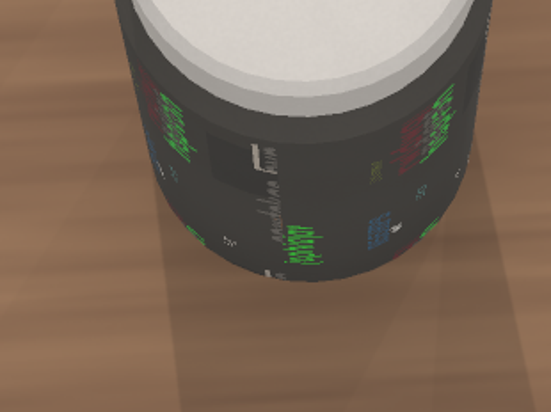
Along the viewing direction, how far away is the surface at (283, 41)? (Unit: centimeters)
48.3
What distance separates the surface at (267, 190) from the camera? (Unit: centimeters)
53
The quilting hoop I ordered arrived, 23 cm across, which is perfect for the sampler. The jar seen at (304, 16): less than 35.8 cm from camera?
no
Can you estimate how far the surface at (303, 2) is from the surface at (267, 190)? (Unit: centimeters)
5.5
